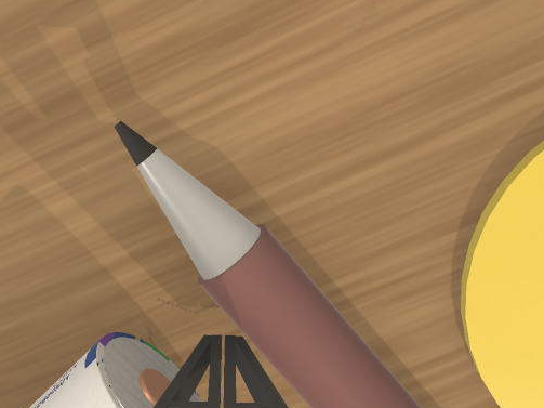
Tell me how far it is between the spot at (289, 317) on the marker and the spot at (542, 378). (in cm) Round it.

6

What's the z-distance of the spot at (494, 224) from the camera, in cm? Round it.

16

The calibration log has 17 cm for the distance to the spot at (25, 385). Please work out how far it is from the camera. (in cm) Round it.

17

